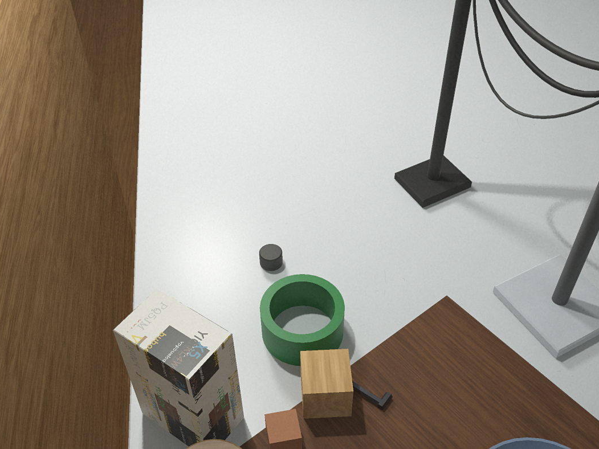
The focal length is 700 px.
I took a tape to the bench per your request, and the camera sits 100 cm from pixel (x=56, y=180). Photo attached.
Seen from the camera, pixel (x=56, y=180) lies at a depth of 100 cm.
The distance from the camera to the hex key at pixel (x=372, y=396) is 61.9 cm.
